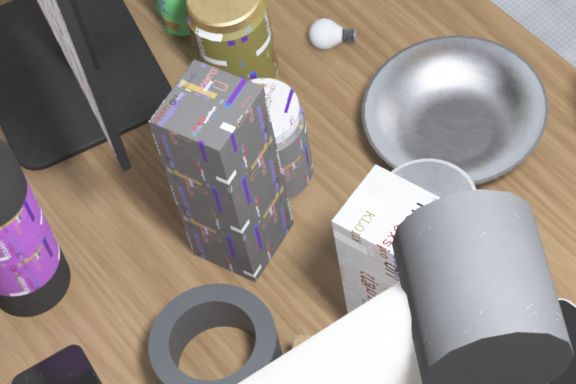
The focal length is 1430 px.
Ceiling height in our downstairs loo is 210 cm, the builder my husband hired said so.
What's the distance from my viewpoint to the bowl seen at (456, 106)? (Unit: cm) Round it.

That's 138 cm.

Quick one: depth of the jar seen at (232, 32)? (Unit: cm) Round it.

That's 134 cm.

